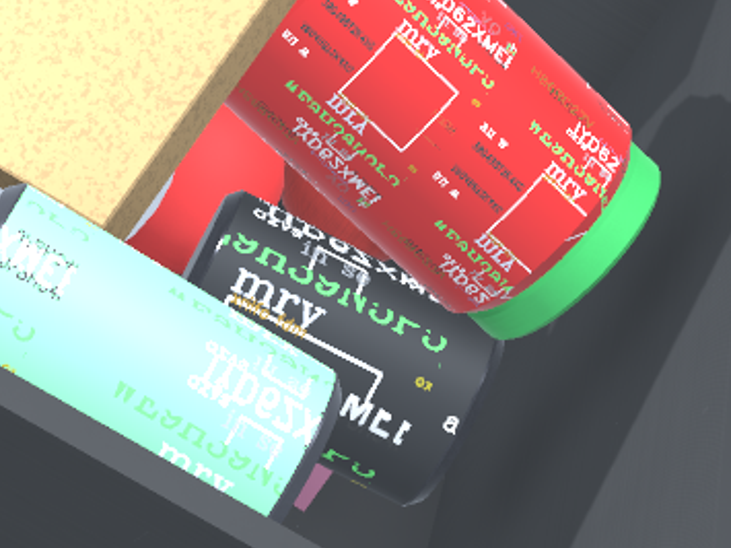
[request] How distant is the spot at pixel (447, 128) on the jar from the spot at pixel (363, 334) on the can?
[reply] Roughly 0.087 metres.
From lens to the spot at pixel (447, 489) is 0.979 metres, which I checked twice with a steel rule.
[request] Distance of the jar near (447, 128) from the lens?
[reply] Roughly 0.797 metres.
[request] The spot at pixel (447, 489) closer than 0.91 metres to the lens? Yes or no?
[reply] No.
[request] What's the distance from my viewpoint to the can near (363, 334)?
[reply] Roughly 0.846 metres.
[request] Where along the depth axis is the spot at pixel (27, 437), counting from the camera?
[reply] Roughly 0.541 metres.
